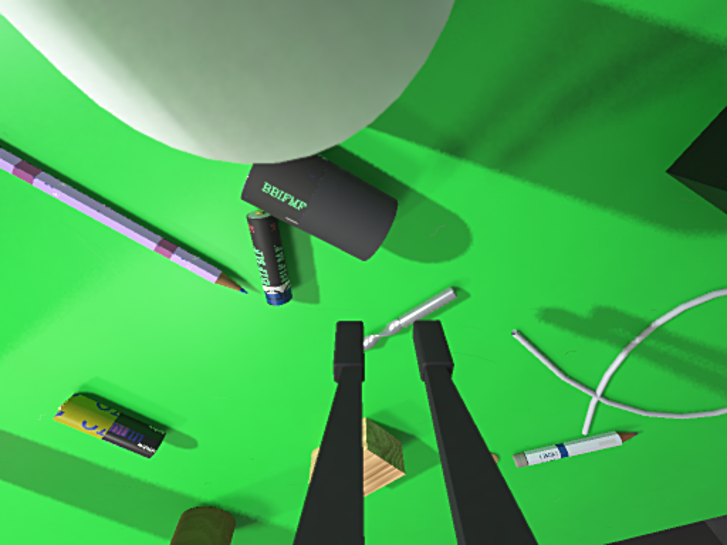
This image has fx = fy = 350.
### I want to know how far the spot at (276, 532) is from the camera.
336 mm.

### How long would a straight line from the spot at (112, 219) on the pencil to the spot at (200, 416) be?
153 mm.

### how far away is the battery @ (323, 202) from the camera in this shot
143 mm.

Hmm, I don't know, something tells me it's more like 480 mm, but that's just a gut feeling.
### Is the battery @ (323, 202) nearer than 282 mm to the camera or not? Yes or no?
Yes.

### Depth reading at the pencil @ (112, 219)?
169 mm.

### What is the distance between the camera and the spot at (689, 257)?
197 mm.

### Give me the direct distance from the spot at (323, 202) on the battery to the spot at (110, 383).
205 mm.

